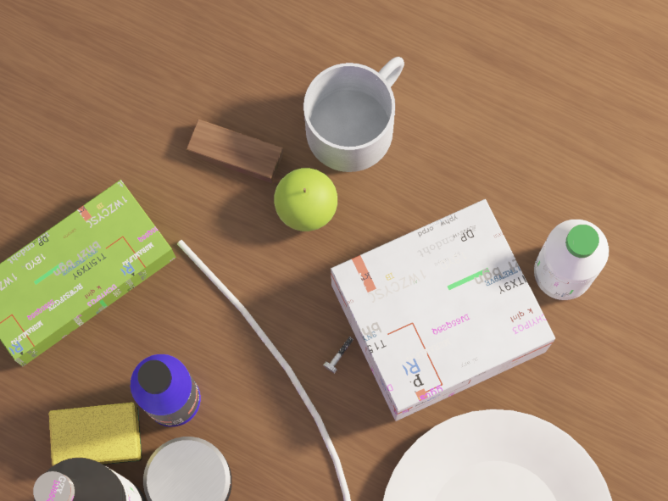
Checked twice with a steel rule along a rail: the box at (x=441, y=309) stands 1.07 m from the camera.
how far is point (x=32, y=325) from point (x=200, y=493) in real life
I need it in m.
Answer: 0.17
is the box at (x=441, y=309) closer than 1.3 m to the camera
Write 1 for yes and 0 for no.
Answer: 1
